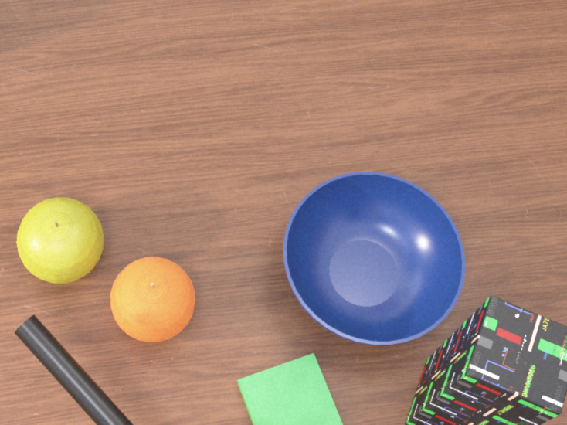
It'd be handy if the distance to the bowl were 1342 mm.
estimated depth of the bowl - 987 mm
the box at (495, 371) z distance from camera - 736 mm
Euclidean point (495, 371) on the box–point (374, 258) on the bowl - 260 mm
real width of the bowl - 169 mm
